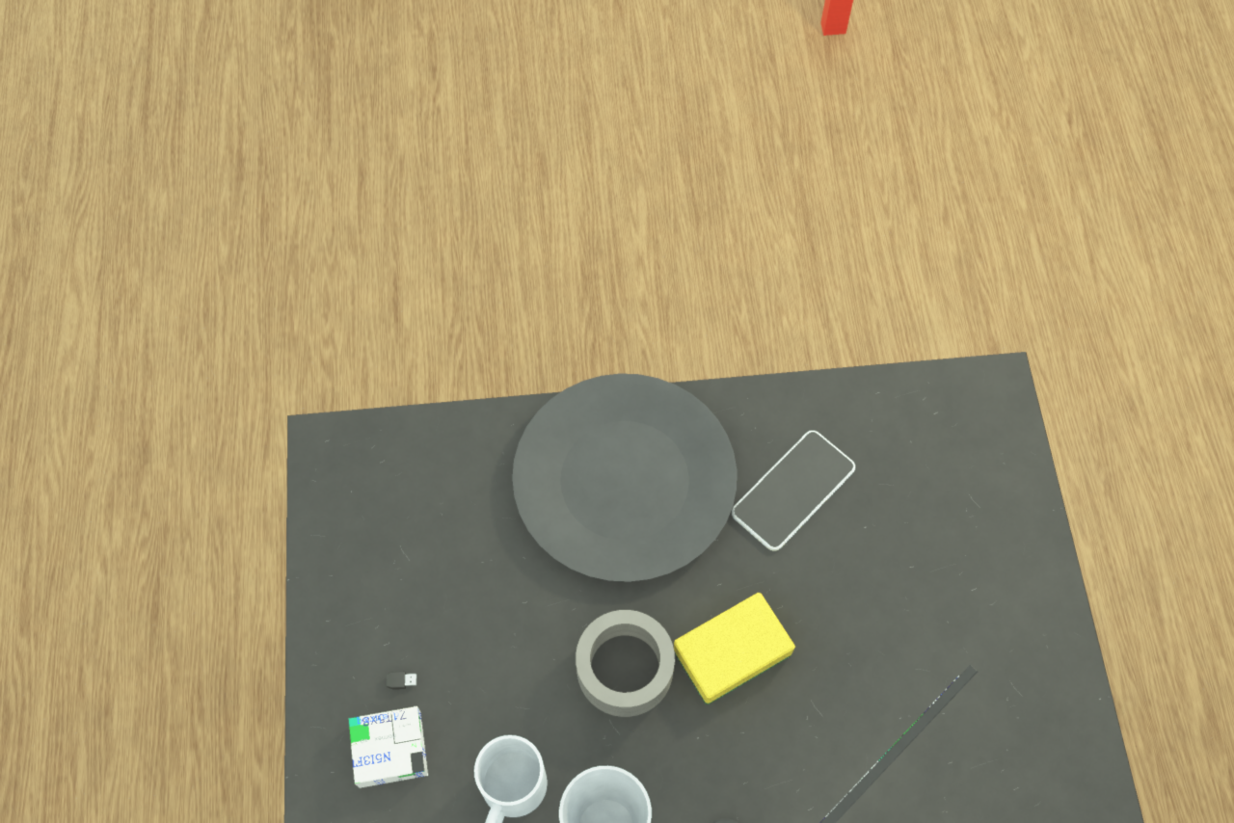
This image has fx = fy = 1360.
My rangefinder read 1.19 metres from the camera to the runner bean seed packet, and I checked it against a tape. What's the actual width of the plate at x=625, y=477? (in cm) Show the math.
Depth ~ 157.9 cm
Edges: (513, 477), (736, 477)
Apparent size = 736 - 513 = 223 px
Actual size = depth * apparent size / focal length = 157.9 * 223 / 1360 = 25.9 cm
